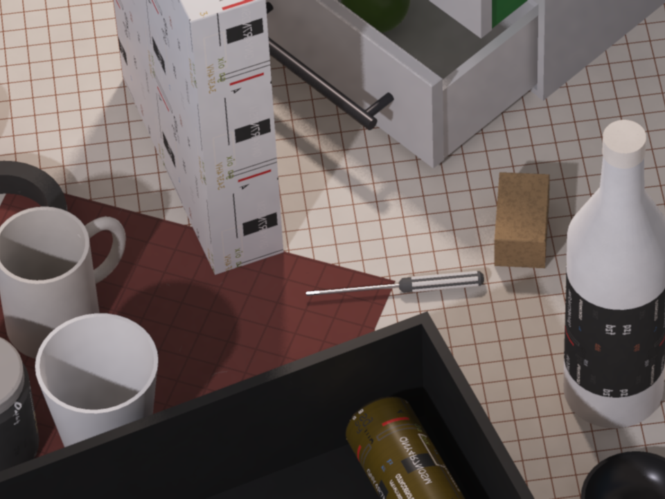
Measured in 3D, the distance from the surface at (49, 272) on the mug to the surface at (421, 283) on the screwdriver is 0.3 meters.
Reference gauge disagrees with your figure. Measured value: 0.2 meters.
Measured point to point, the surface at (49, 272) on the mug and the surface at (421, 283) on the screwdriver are 0.2 meters apart.
